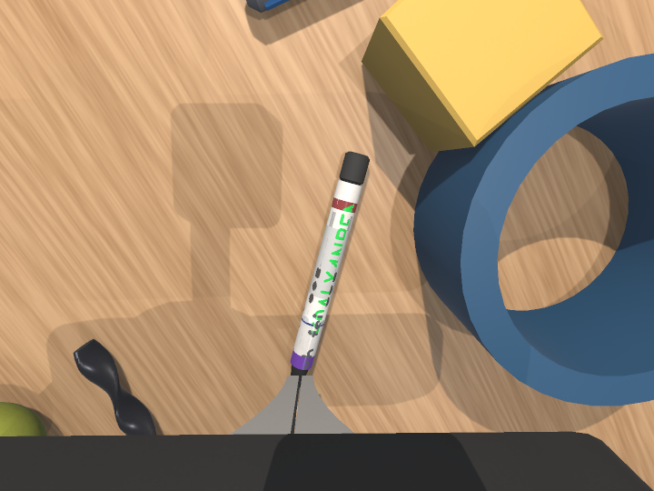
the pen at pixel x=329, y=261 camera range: 0.134 meters
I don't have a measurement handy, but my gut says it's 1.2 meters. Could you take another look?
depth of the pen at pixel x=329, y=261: 0.134 meters
